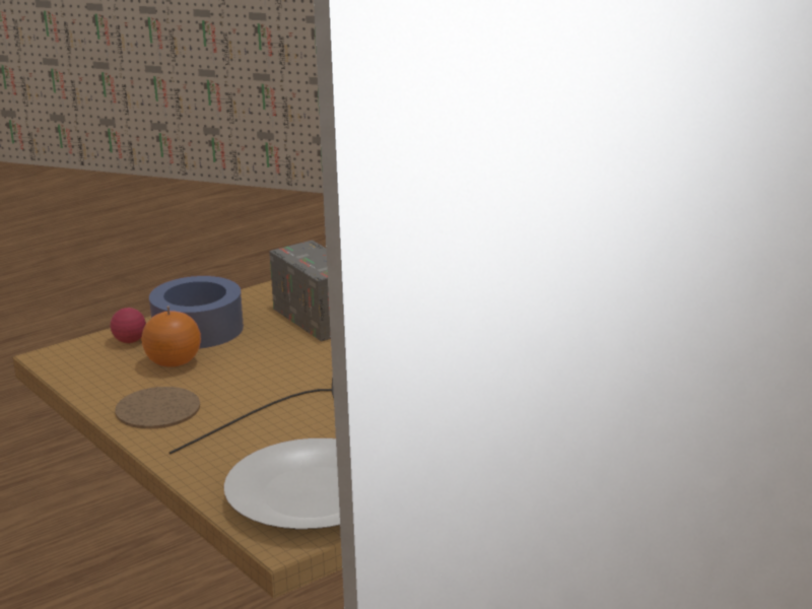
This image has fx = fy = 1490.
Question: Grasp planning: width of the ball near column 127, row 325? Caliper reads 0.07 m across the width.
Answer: 0.07 m wide.

